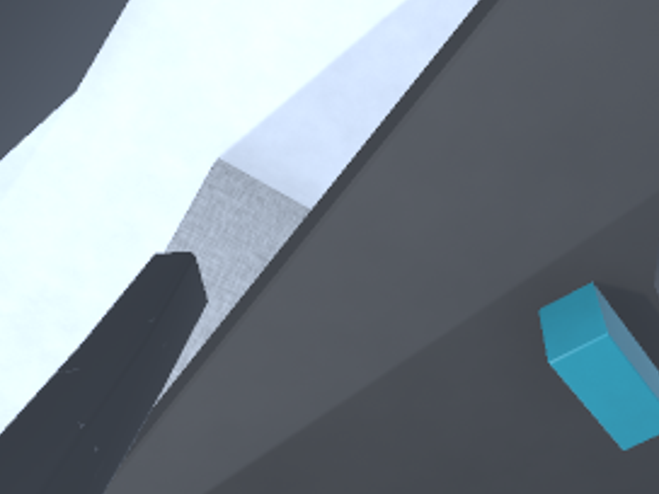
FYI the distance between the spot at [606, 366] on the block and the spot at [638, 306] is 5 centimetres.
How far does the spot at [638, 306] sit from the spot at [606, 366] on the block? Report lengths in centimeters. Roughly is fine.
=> 5 centimetres
